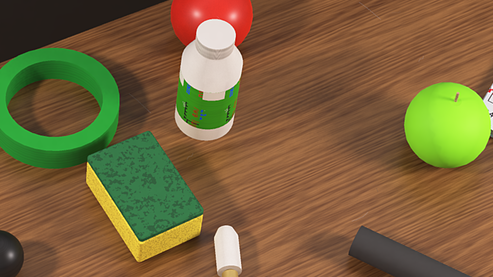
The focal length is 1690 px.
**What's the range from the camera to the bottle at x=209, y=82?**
1.3 metres.

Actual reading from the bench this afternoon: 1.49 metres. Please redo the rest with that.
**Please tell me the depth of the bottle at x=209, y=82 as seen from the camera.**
The camera is 1.49 metres from the bottle at x=209, y=82.

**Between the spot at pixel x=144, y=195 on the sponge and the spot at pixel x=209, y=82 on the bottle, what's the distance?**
0.12 metres

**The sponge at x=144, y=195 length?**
It's 0.1 metres long.

